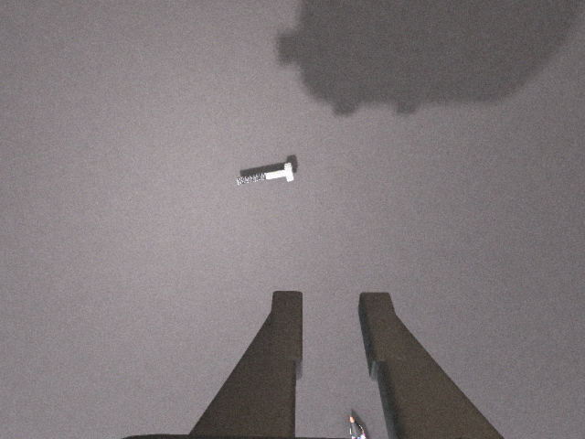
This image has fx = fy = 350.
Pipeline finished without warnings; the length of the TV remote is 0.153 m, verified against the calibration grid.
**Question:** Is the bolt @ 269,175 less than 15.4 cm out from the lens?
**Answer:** no

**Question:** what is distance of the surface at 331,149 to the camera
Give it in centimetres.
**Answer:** 18.2

